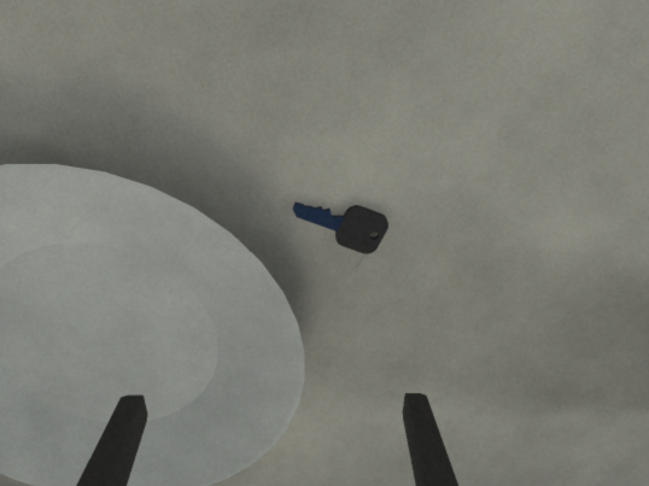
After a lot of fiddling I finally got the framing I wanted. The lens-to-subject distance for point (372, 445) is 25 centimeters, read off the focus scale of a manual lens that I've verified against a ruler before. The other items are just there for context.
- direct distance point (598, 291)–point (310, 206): 12 centimeters
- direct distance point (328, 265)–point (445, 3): 9.6 centimeters
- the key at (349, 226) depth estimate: 18.7 centimeters
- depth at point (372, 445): 25 centimeters
